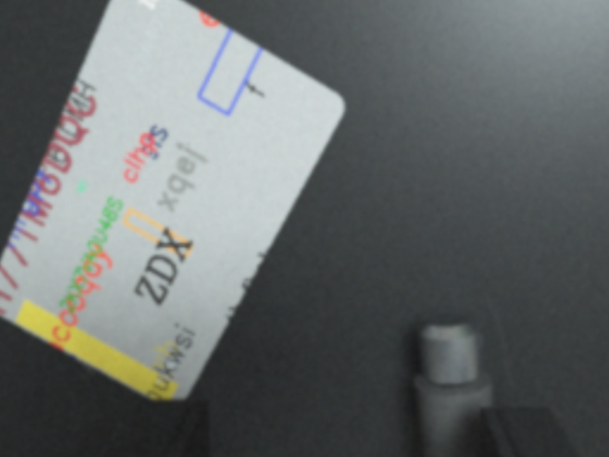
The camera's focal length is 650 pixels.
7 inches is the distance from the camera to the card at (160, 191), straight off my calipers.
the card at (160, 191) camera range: 7 inches.
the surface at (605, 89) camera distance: 6 inches.
